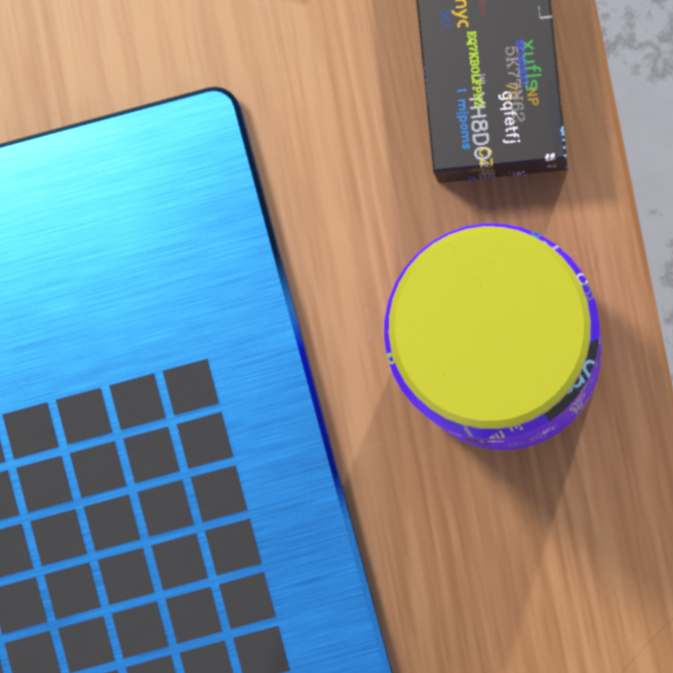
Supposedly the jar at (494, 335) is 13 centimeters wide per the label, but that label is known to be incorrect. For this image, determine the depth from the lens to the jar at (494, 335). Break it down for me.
Real span ≈ 6.9 cm
Opposite edges: (384, 336), (600, 336)
Apparent span = 600 - 384 = 216 px
Focal length ≈ 3550 px
Distance = focal length × real span / apparent span = 3550 × 6.9 / 216 = 113.4 cm
